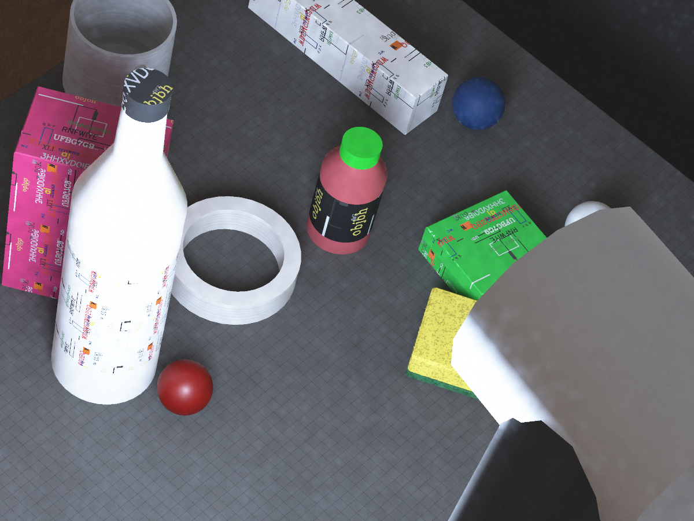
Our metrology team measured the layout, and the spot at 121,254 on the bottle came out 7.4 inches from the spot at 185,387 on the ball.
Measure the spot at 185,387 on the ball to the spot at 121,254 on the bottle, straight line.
7.4 inches
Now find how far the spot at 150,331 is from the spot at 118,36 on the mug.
16.4 inches
